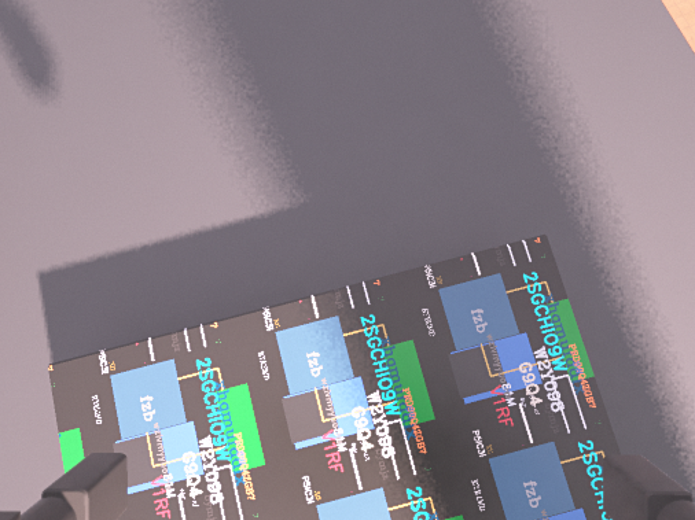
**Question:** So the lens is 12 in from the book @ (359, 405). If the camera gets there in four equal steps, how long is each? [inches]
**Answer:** 3 in

